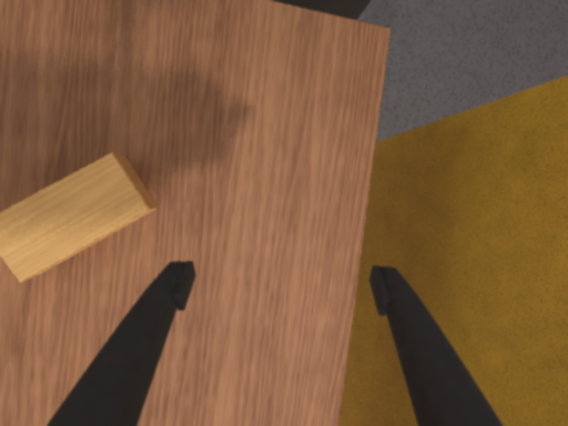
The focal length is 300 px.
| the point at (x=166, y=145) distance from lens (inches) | 10.6 |
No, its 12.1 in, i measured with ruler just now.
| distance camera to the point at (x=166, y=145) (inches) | 12.1 |
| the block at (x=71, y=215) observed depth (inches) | 10.5 |
